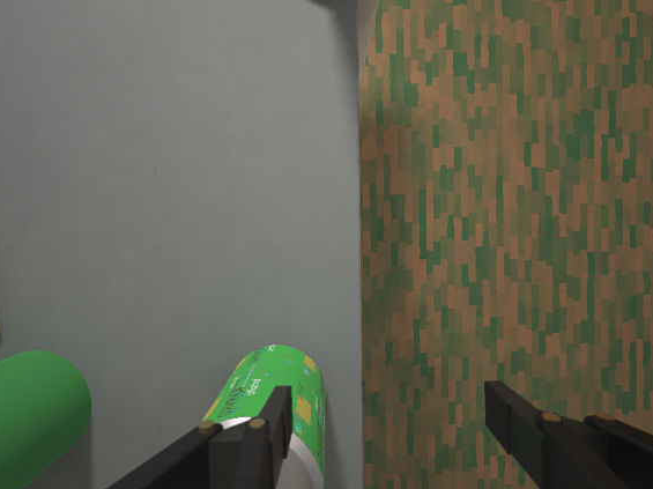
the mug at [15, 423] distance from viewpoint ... 21.6 cm
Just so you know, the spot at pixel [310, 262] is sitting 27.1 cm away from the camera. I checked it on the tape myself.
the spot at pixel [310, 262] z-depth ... 27.1 cm
